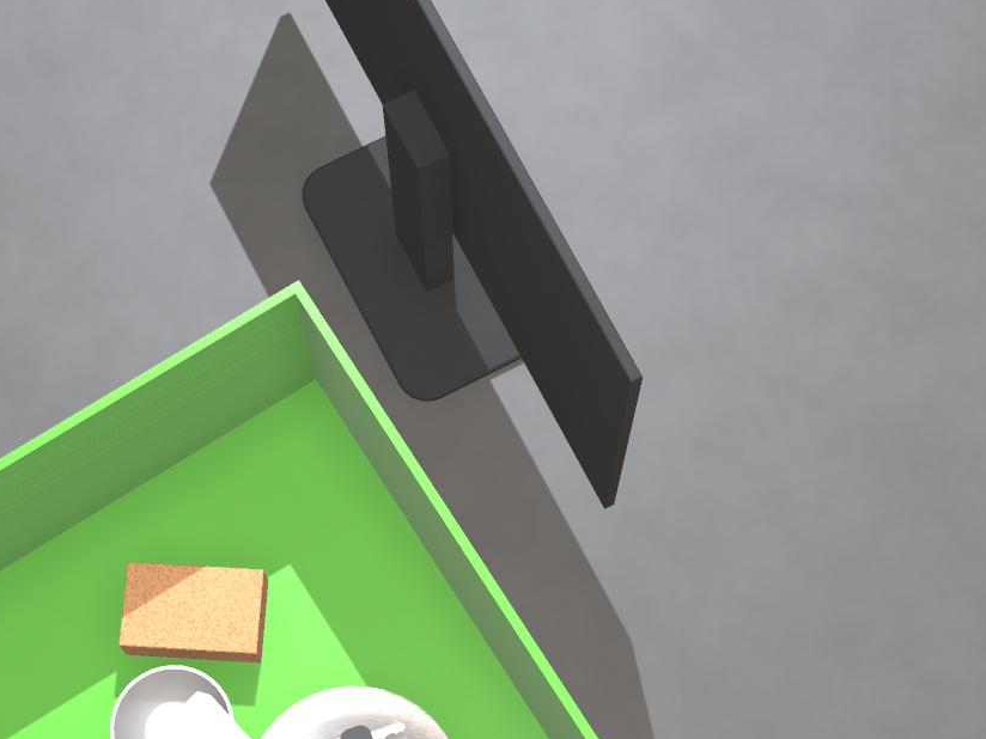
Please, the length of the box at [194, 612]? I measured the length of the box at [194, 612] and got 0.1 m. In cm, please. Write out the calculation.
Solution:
Real size ≈ 10.0 cm (given)
So the length is 10.0 cm.
